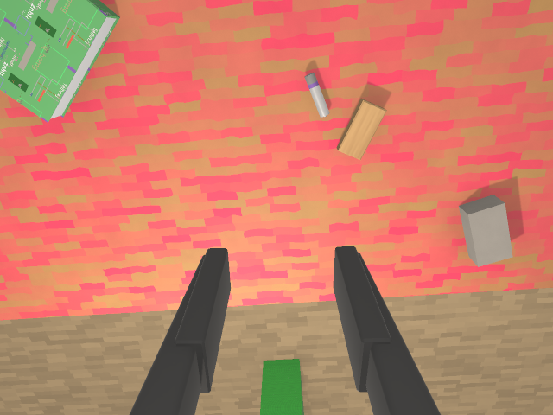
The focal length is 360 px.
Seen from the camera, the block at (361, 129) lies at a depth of 371 mm.
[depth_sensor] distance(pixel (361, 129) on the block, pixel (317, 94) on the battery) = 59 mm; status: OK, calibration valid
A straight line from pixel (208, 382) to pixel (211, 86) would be 342 mm long.
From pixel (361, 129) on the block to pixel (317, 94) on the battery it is 59 mm.
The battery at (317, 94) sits 368 mm from the camera.
